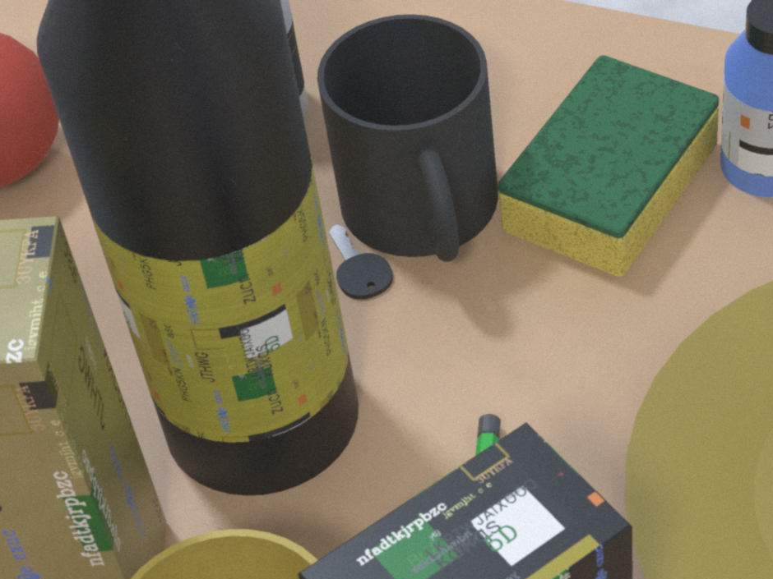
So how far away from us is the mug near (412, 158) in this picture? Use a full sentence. The mug near (412, 158) has a depth from the camera of 85.8 cm.
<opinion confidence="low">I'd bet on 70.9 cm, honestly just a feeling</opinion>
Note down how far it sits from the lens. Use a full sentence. The distance between the lens and the mug near (412, 158) is 85.8 cm.
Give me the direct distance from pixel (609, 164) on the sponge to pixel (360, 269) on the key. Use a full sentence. Taking depth into account, pixel (609, 164) on the sponge and pixel (360, 269) on the key are 13 cm apart.
